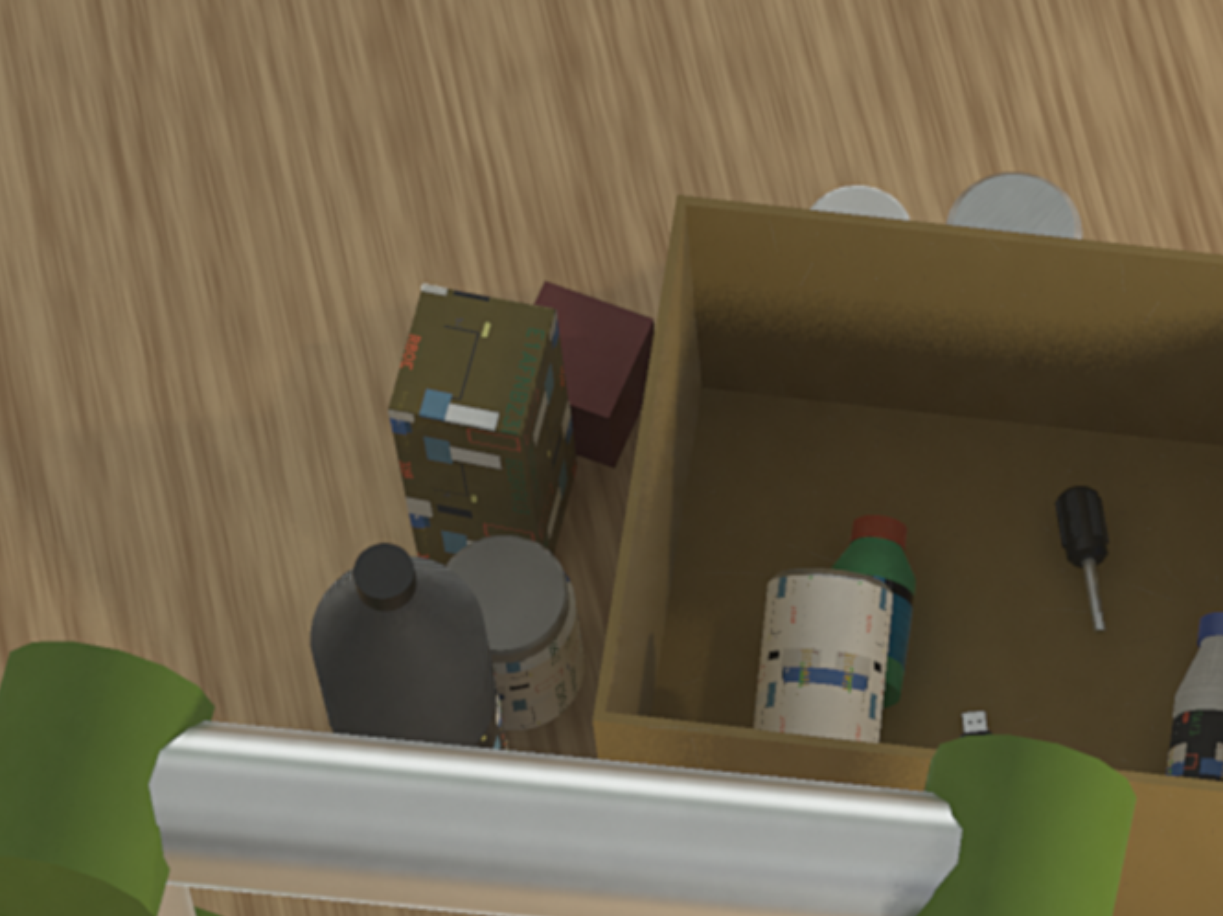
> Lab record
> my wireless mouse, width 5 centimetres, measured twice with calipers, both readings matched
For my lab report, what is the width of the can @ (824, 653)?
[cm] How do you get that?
Depth ≈ 309.2 cm
Edges: (761, 646), (886, 659)
Span in the image = √((886 − 761)² + (659 − 646)²) = 126 px
Focal length ≈ 5880 px
Real span = depth × span in the image / focal length = 309.2 × 126 / 5880 = 6.6 cm
